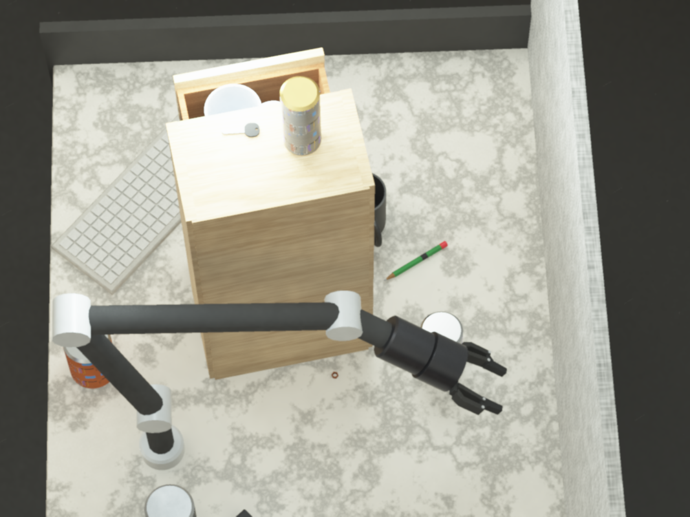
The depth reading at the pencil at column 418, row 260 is 3.77 metres.
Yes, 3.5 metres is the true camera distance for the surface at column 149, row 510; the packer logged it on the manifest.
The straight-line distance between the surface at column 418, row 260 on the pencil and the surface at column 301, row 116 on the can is 0.69 metres.
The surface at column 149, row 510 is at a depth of 3.5 metres.
